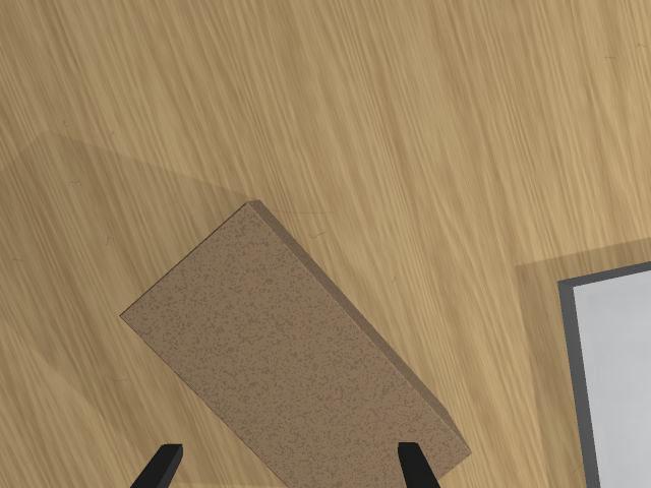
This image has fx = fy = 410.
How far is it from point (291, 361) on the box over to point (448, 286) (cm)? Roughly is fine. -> 11 cm
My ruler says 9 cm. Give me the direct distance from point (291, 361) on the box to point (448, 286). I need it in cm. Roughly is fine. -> 9 cm
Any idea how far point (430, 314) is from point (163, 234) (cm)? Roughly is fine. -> 14 cm
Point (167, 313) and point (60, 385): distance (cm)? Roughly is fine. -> 10 cm
